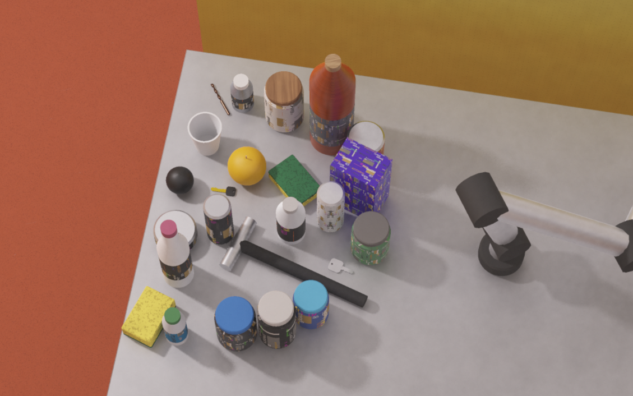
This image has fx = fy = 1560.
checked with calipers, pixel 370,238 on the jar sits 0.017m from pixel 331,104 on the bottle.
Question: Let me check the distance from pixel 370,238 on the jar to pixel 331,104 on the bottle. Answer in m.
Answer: Roughly 0.26m. The 0.017m figure must have the wrong number or unit.

